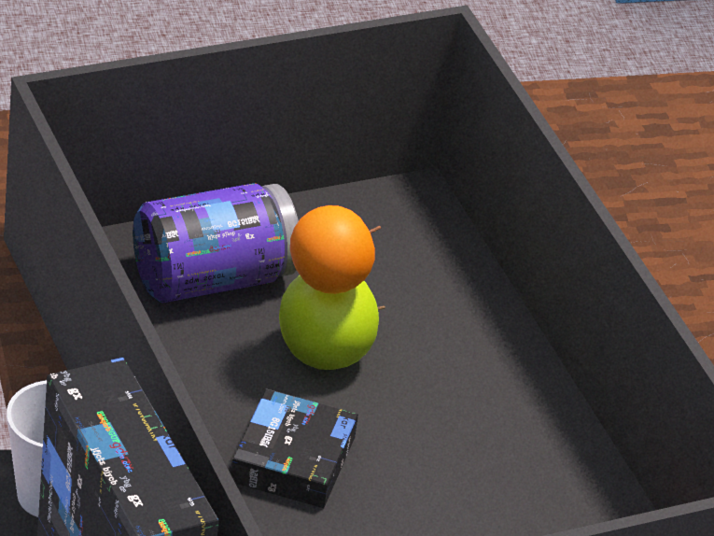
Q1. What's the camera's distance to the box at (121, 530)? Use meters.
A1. 2.28

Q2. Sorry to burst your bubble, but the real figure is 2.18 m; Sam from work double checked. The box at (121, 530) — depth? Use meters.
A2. 2.18

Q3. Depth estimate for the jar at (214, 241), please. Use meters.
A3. 2.58

